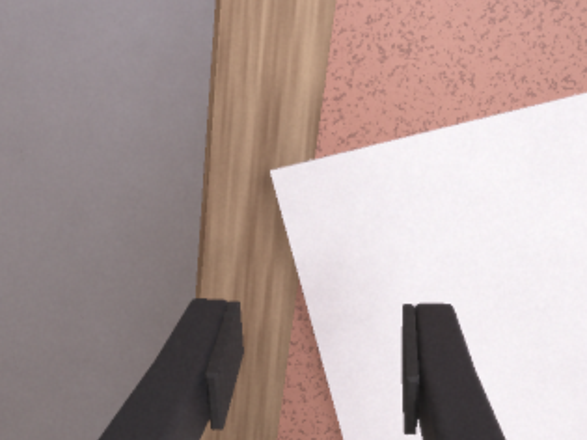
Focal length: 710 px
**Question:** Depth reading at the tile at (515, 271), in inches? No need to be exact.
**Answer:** About 8 inches

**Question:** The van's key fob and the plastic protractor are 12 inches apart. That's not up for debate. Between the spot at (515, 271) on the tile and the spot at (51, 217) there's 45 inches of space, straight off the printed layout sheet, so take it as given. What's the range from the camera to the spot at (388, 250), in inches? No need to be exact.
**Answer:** About 8 inches

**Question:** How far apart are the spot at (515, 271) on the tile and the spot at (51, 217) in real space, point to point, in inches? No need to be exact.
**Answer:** 45 inches

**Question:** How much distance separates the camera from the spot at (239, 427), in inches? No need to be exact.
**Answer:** About 9 inches

